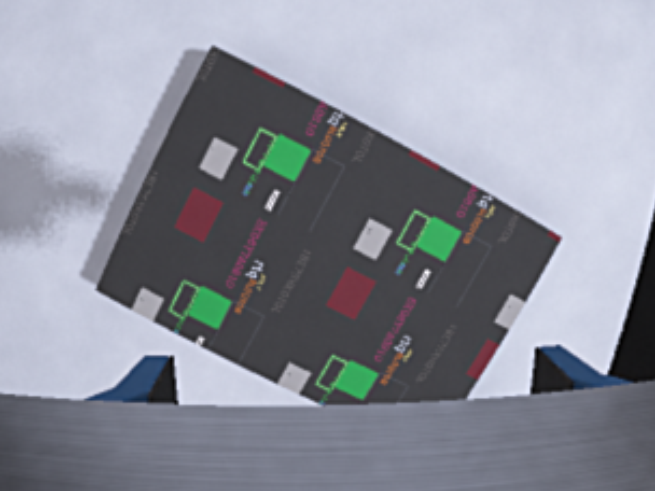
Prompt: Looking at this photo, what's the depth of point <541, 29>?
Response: Around 351 millimetres.

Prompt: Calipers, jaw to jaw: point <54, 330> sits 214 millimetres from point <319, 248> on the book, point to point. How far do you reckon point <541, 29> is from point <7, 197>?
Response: Around 405 millimetres.

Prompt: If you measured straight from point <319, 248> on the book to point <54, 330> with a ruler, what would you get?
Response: 214 millimetres.

